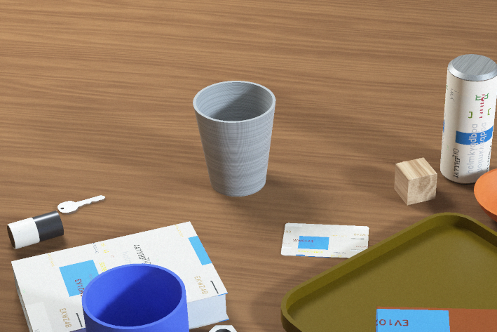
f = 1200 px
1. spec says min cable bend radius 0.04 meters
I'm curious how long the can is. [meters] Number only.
0.14
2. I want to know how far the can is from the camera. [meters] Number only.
1.24
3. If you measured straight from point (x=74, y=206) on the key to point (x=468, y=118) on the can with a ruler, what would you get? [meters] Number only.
0.42
